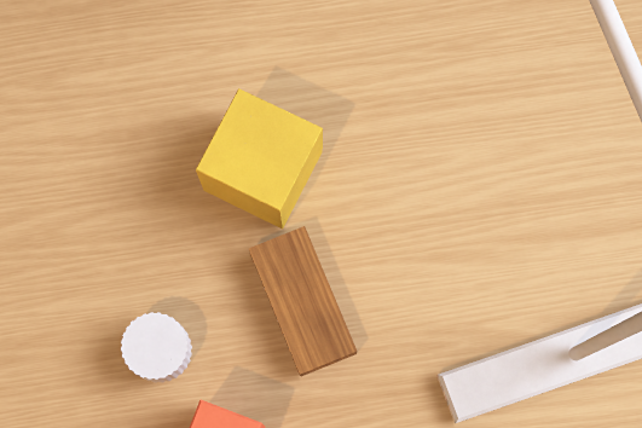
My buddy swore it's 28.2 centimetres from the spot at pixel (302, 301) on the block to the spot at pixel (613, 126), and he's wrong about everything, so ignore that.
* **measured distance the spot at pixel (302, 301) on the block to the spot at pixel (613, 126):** 22.2 centimetres
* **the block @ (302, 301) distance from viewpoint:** 74.7 centimetres
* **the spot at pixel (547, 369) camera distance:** 74.7 centimetres
